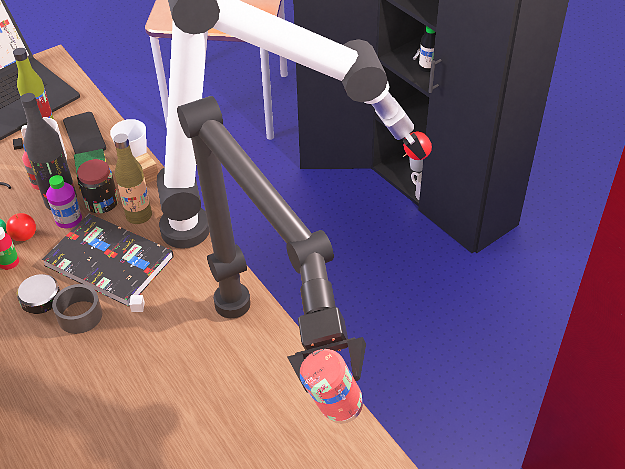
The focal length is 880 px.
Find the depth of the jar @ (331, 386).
127cm
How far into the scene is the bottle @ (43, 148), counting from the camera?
189cm
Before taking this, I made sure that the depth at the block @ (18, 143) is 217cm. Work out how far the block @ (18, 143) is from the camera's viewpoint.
217cm
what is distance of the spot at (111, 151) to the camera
216cm
